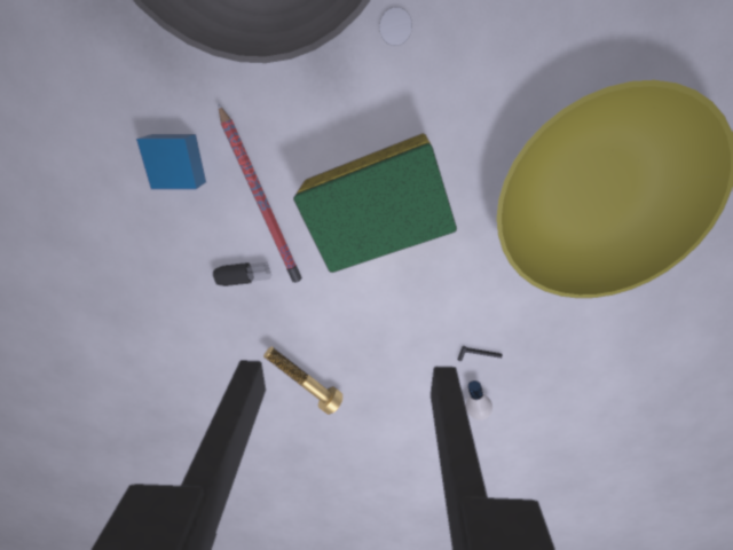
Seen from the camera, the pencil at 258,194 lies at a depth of 10 in.
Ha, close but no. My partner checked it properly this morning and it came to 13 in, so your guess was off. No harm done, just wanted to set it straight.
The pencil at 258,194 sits 13 in from the camera.
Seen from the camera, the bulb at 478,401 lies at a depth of 17 in.
